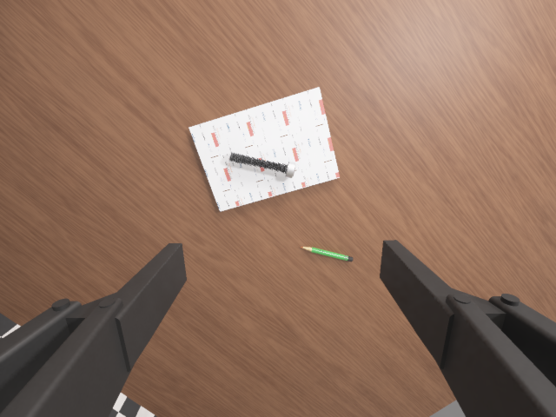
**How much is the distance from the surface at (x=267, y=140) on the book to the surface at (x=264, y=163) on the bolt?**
Estimated: 3.8 cm.

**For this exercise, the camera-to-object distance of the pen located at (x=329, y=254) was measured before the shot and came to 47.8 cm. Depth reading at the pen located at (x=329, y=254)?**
Based on your figure, 47.8 cm.

